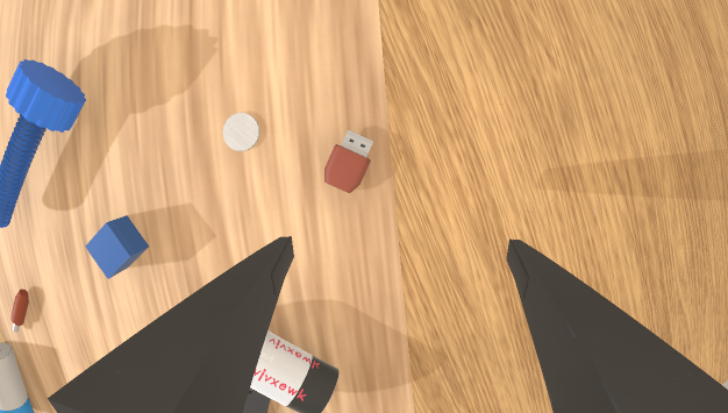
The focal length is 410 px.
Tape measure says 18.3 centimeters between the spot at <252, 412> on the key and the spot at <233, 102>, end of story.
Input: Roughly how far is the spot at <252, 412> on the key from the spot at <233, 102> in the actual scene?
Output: 18.3 centimeters.
